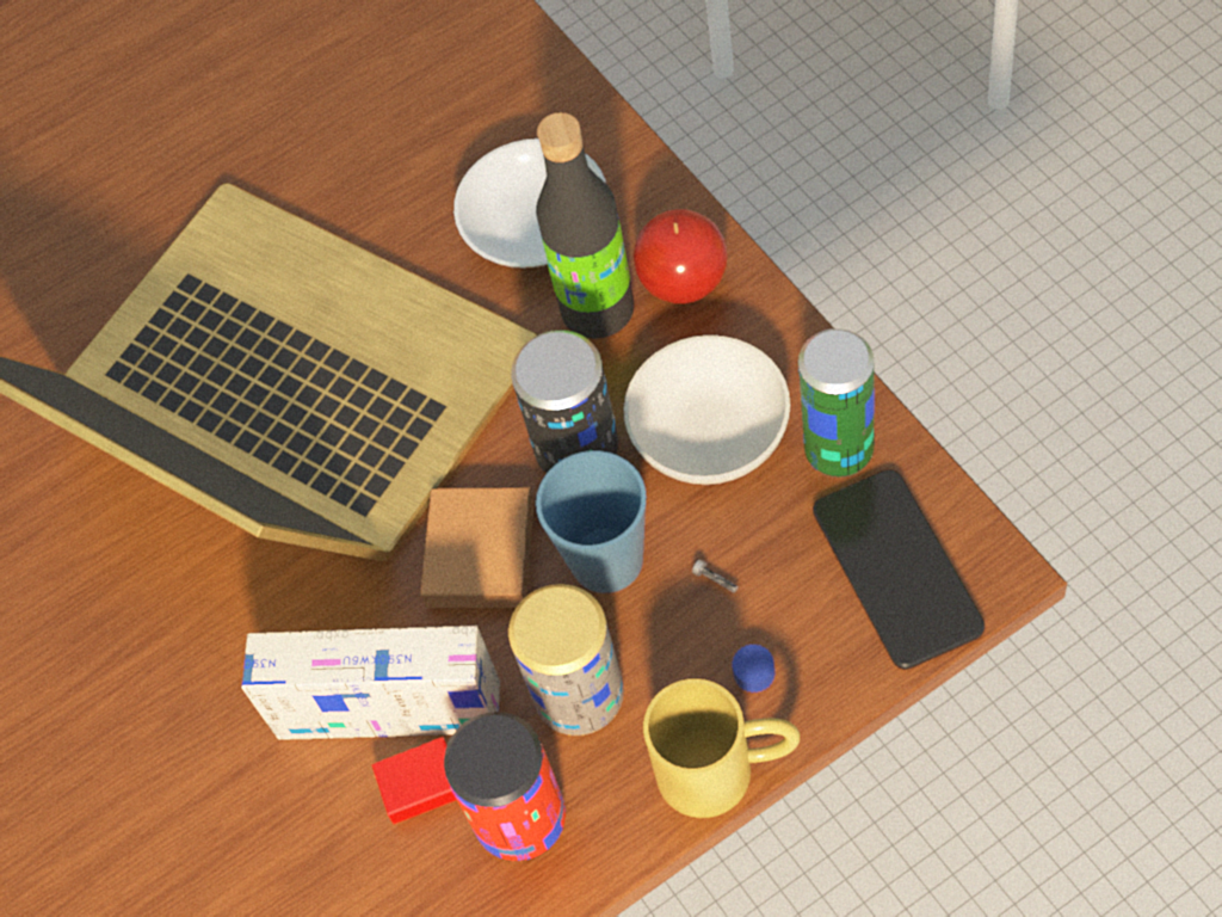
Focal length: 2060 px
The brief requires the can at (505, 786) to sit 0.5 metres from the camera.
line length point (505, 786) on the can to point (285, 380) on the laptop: 0.45 metres
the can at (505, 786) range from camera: 1.34 metres
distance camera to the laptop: 1.64 metres
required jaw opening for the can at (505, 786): 0.06 metres
